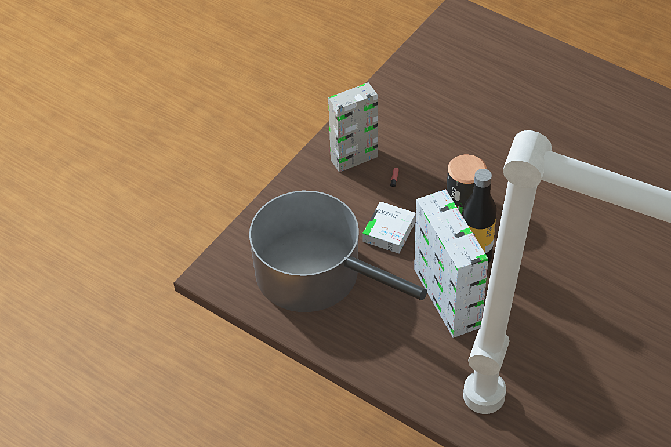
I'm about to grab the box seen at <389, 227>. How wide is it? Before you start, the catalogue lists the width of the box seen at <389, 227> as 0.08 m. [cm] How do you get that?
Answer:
Real size = 8.0 cm (your figure)
No estimate is needed, so the answer is 8.0 cm.
